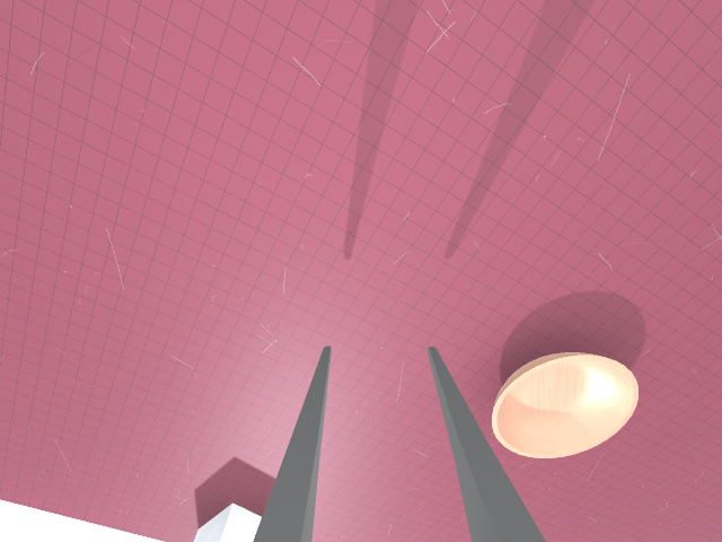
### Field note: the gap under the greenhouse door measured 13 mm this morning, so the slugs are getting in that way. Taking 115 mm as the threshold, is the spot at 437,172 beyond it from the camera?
Yes

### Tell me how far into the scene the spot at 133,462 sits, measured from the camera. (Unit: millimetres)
Somewhere near 238 mm.

